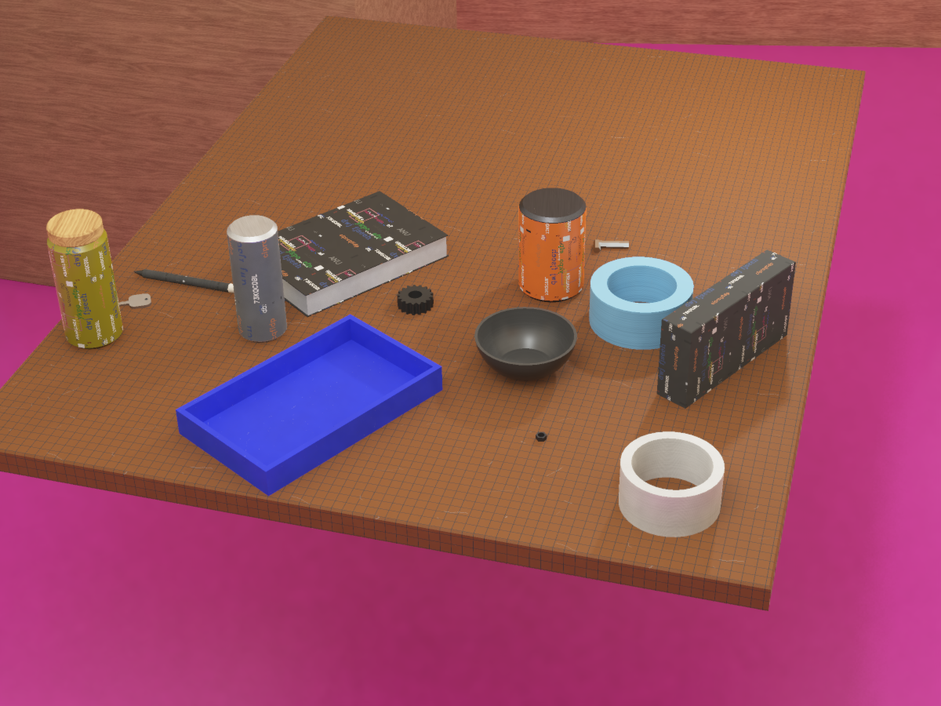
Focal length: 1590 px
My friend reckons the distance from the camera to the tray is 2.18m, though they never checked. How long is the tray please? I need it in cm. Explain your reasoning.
Distance ≈ 160.6 cm
Edge pixels: (214, 457), (411, 349)
Size in the image = sqrt((411 - 214)^2 + (457 - 349)^2) = 225 px
True size = distance * size in the image / focal length = 160.6 * 225 / 1590 = 22.7 cm
